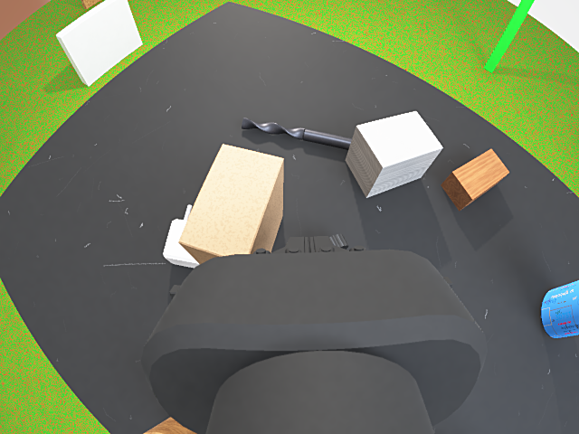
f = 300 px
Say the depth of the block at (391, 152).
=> 223 mm
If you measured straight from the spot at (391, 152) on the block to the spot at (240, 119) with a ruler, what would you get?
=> 160 mm
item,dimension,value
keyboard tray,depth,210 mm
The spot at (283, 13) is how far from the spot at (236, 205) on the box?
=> 2113 mm
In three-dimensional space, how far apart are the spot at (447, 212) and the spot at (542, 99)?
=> 2362 mm
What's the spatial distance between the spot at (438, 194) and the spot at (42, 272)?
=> 403 mm
